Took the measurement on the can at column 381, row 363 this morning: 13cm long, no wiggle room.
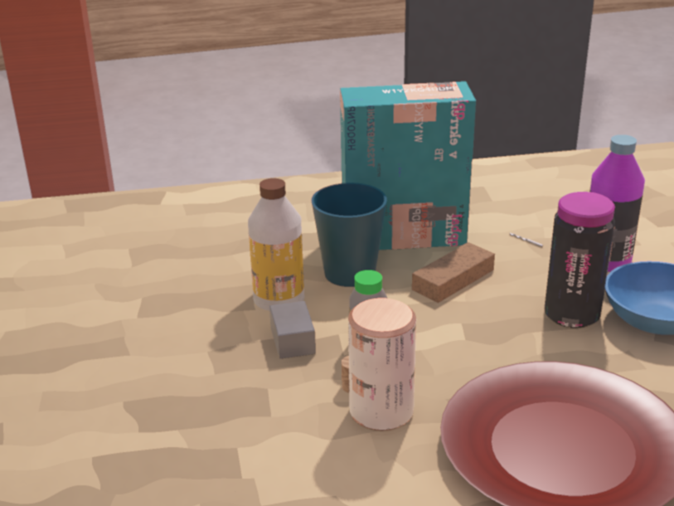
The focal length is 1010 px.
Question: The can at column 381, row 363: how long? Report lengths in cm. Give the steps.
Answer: Real size = 13.0 cm (from the question)
There's nothing to calculate: the length is 13.0 cm.
